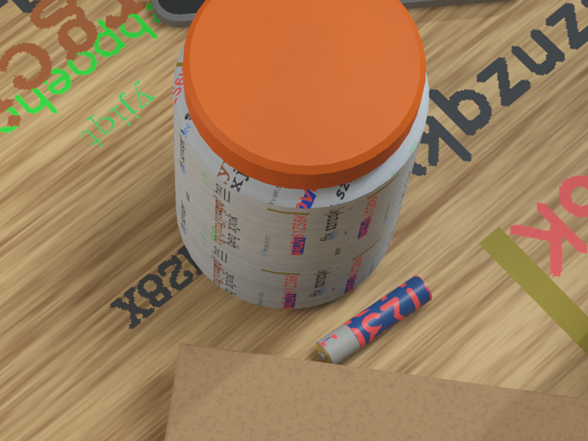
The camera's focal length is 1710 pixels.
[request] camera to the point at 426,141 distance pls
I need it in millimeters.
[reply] 632
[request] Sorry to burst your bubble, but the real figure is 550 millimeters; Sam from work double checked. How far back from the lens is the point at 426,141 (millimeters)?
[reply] 550
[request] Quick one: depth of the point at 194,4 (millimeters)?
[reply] 556
